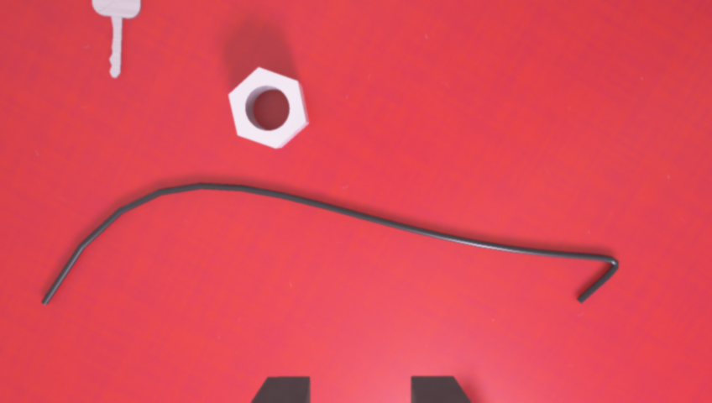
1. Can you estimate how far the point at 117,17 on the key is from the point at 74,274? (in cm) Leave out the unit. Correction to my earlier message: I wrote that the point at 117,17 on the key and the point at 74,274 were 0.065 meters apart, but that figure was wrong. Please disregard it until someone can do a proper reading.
15.7
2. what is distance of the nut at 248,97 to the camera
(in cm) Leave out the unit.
25.1
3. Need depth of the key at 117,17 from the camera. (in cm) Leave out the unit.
25.8
